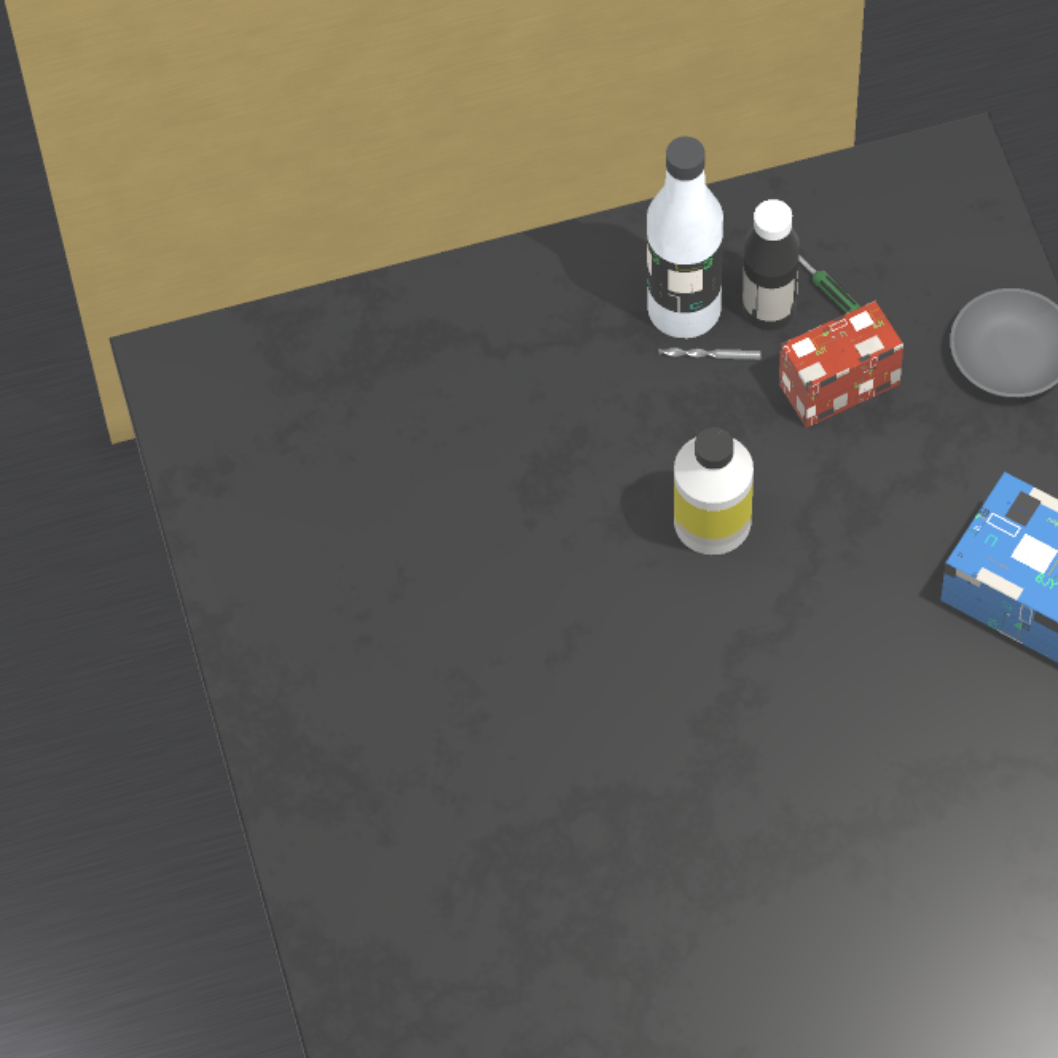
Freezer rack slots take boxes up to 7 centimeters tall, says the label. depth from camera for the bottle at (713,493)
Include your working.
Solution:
Physical size ≈ 5.9 cm
Edge pixels: (674, 490), (751, 490)
Apparent size = 751 - 674 = 77 px
Focal length ≈ 4150 px
Distance = focal length × physical size / apparent size = 4150 × 5.9 / 77 = 318.0 cm
